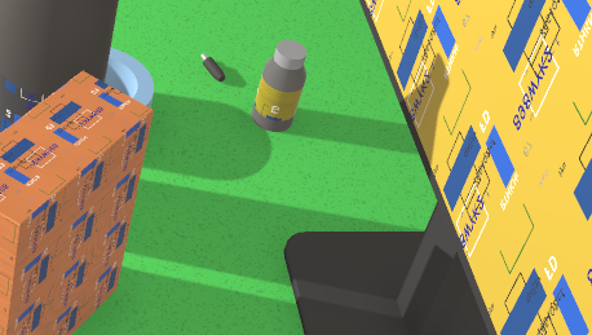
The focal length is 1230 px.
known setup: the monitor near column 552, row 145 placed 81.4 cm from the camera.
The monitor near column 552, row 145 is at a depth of 81.4 cm.
